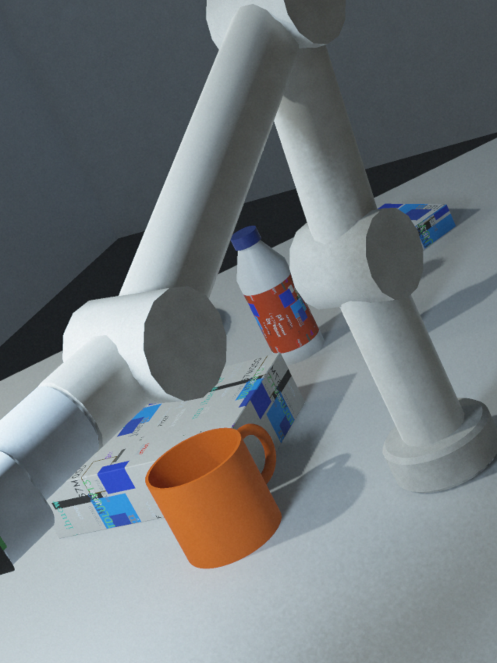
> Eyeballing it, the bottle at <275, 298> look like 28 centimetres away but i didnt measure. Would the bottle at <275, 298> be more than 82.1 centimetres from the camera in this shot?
Yes
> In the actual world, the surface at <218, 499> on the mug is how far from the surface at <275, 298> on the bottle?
36.2 centimetres
